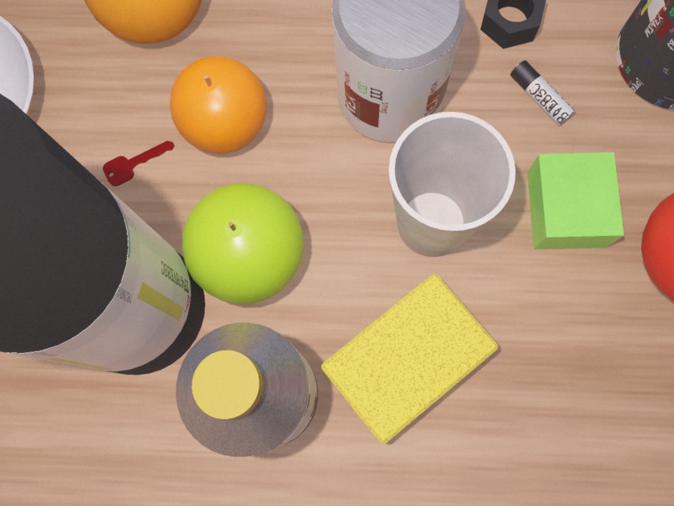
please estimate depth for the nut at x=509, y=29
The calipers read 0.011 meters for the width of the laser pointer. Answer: 0.47 meters
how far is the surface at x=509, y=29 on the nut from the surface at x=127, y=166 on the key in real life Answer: 0.28 meters
